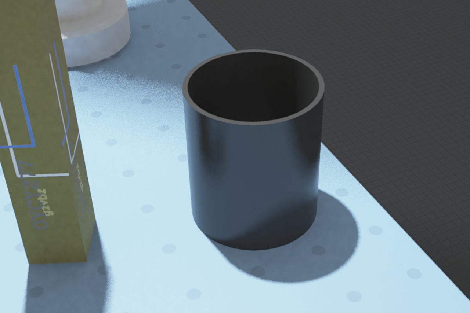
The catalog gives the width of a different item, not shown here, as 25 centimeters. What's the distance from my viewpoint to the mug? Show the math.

Actual size ≈ 7.9 cm
Opposite edges: (187, 150), (320, 150)
Size in pixels = 320 - 187 = 133 px
Focal length ≈ 730 px
Depth = focal length × actual size / size in pixels = 730 × 7.9 / 133 = 43.4 cm
